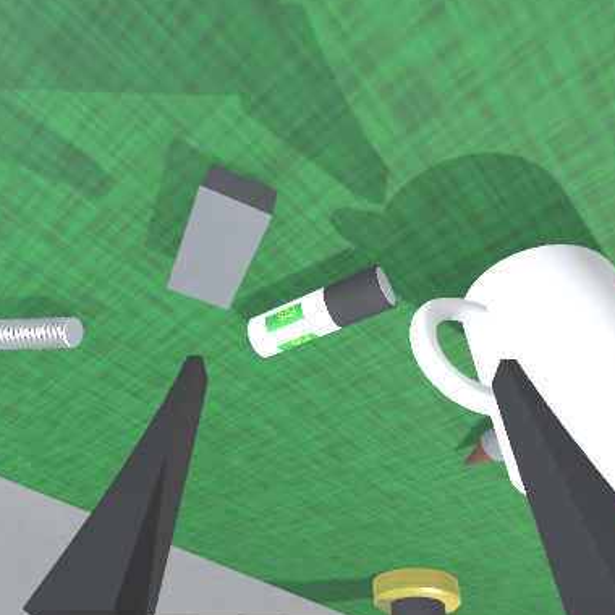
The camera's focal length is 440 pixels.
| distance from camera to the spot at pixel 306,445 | 12.2 inches |
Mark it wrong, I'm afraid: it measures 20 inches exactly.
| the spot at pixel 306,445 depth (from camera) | 20 inches |
